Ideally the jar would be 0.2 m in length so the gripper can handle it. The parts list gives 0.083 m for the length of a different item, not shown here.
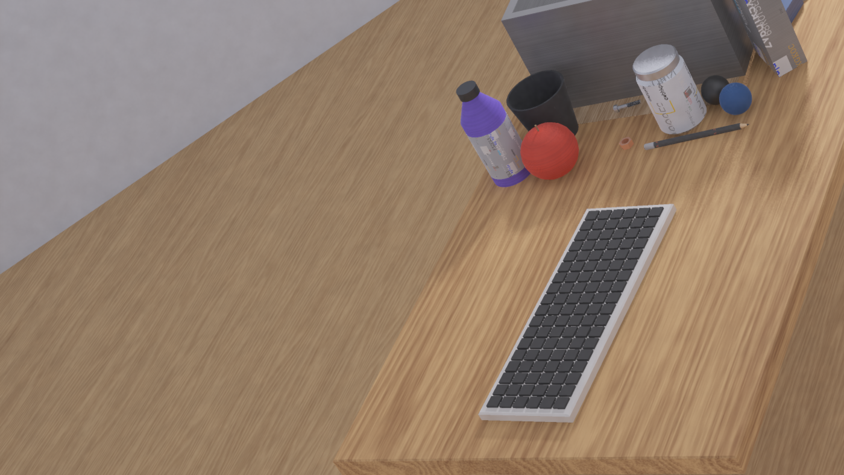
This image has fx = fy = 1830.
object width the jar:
0.07 m
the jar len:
0.12 m
